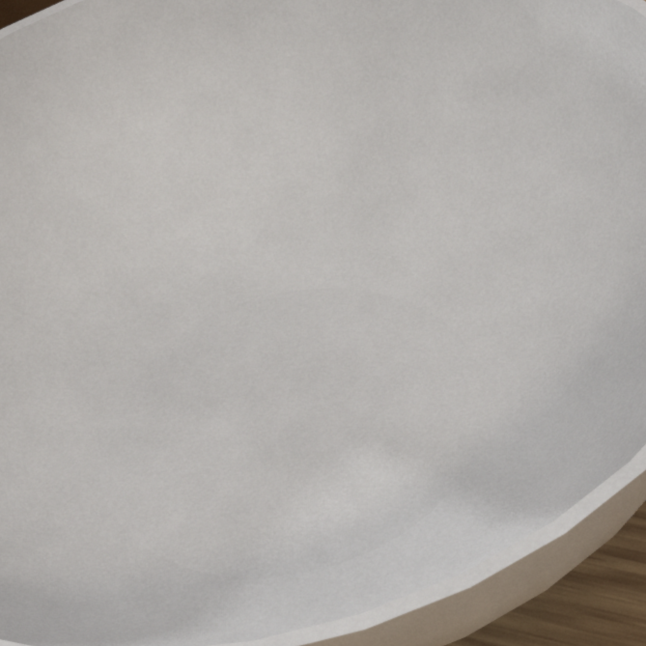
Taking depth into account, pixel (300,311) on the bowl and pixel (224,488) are 0.049 m apart.
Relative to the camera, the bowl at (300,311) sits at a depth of 0.418 m.
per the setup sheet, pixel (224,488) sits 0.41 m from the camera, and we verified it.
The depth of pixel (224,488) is 0.41 m.
